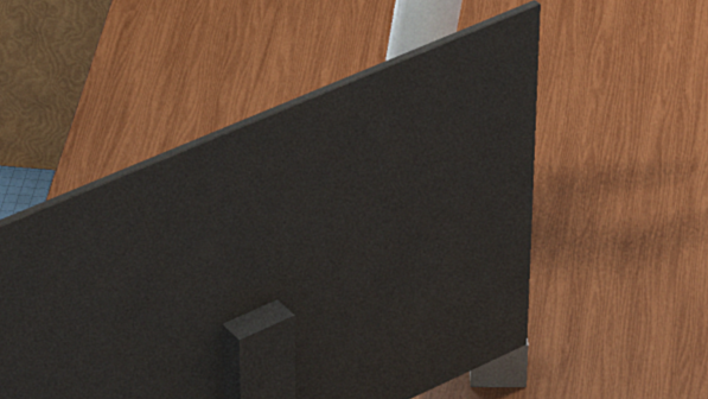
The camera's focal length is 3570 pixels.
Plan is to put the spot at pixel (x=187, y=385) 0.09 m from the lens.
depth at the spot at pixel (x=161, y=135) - 3.61 m
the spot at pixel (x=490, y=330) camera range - 3.15 m
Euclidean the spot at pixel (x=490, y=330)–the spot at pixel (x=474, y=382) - 0.16 m
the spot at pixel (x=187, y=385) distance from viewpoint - 2.94 m
